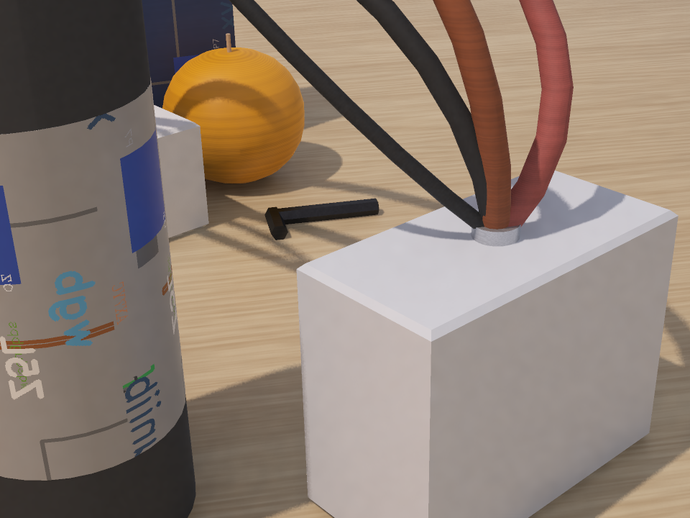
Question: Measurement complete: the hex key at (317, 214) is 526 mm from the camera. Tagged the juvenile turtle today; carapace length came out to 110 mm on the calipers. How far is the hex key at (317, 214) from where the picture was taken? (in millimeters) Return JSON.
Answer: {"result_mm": 526}

